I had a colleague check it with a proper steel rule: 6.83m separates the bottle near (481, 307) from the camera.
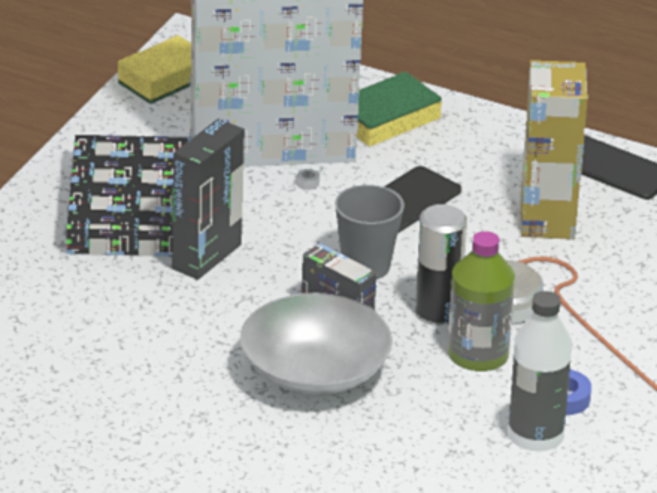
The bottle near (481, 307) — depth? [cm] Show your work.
Distance = 683.0 cm (given)
So the depth is 683.0 cm.
